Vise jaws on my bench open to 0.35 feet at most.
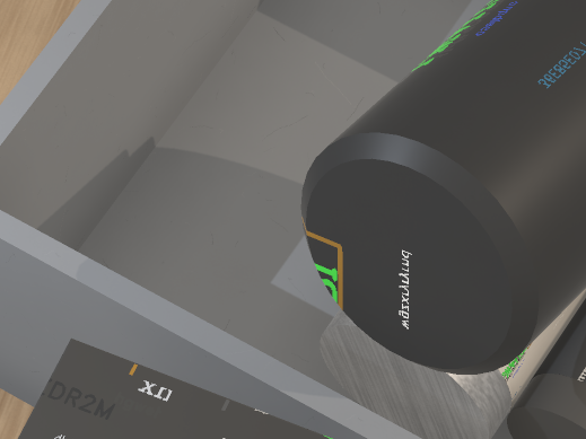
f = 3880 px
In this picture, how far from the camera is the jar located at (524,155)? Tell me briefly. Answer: That's 4 feet.
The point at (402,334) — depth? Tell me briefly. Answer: Estimated at 4 feet.
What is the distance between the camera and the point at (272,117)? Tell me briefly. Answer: 5 feet from the camera.
